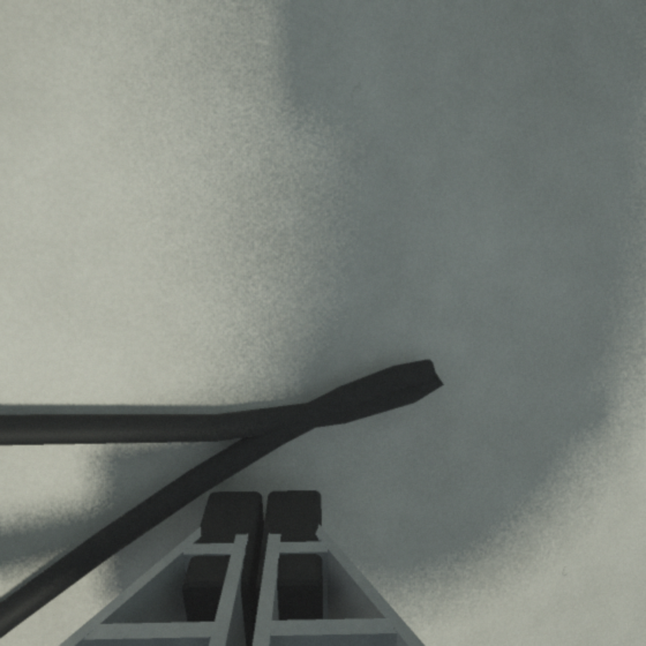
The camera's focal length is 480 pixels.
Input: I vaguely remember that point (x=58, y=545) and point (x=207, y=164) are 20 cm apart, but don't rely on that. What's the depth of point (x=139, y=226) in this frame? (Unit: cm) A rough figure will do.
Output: roughly 8 cm
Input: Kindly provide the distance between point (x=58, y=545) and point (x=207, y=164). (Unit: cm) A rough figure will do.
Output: roughly 7 cm
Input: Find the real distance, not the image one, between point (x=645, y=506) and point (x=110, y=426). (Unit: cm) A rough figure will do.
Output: roughly 13 cm
